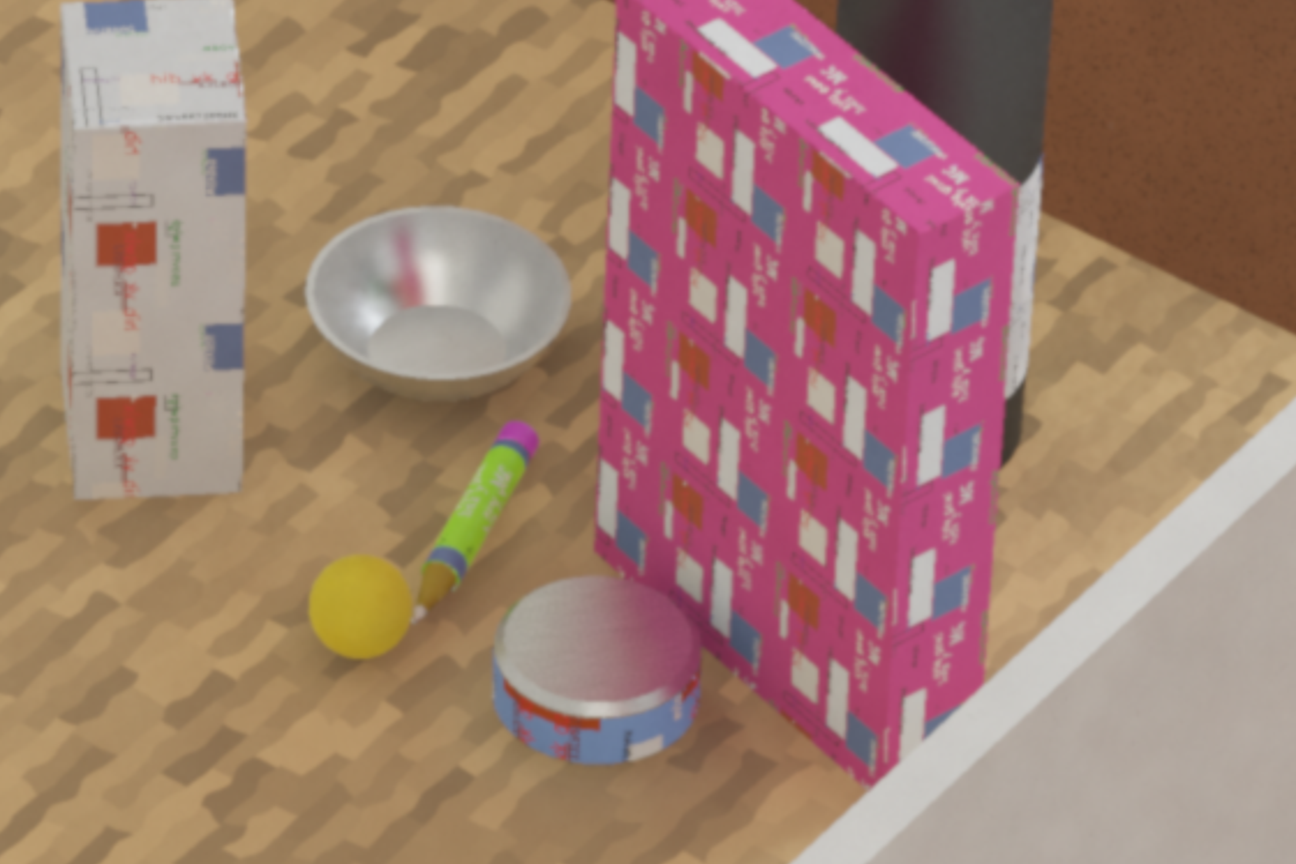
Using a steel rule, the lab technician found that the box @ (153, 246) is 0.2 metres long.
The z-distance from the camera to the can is 4.3 metres.
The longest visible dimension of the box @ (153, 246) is 0.2 metres.
